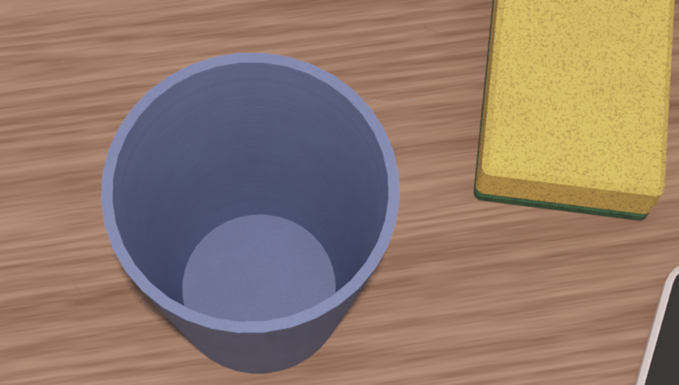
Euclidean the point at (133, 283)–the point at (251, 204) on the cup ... 2 inches
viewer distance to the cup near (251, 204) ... 19 inches
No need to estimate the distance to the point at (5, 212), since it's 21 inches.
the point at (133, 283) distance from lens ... 21 inches
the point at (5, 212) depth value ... 21 inches
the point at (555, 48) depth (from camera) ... 21 inches
